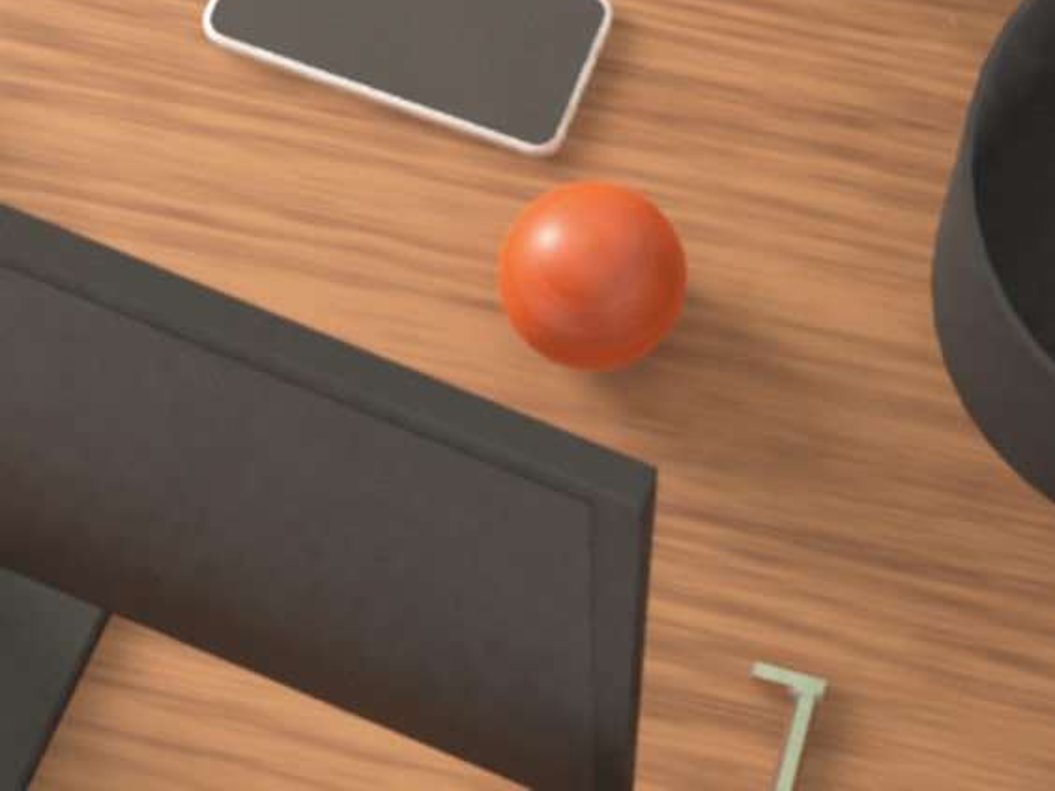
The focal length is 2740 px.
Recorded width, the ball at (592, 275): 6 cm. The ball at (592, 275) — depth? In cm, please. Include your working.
Real span ≈ 6.0 cm (given)
Opposite edges: (526, 343), (660, 209)
Span in pixels = √((660 - 526)² + (343 - 209)²) = 190 px
Distance = focal length · real span / span in pixels = 2740 · 6.0 / 190 = 86.5 cm
